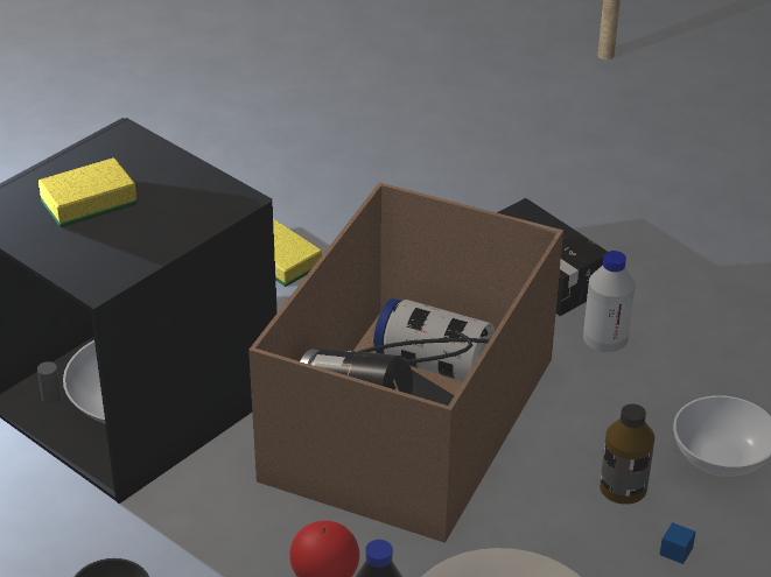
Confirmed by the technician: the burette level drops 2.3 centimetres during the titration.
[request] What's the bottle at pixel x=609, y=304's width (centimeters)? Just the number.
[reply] 6
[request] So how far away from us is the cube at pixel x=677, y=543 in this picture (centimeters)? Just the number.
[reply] 217
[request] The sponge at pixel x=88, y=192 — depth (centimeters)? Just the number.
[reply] 216
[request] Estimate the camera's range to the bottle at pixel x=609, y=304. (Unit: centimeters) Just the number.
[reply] 243
